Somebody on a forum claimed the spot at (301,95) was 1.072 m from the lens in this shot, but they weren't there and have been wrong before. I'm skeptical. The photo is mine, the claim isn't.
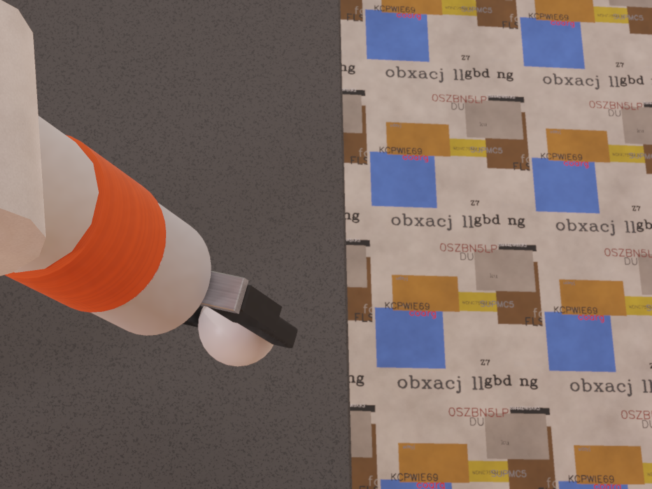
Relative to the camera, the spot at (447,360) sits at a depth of 1.668 m.
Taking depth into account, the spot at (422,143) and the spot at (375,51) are 0.147 m apart.
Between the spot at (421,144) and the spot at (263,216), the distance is 0.854 m.
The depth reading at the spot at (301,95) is 0.988 m.
